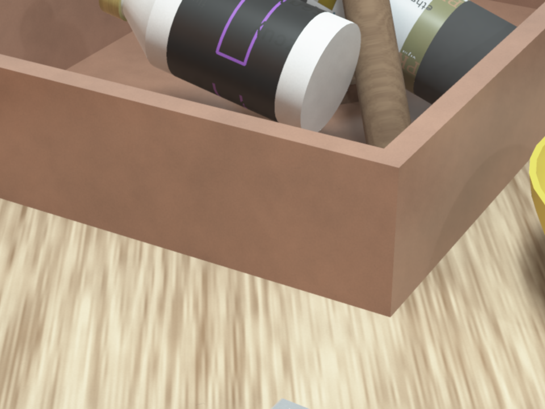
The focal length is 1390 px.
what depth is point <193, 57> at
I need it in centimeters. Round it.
70cm.

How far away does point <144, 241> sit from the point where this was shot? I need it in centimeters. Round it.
67cm.

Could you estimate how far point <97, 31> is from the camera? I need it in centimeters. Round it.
87cm.

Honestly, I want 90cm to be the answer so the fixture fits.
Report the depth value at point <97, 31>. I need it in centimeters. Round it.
87cm.

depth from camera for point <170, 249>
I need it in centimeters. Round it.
67cm.

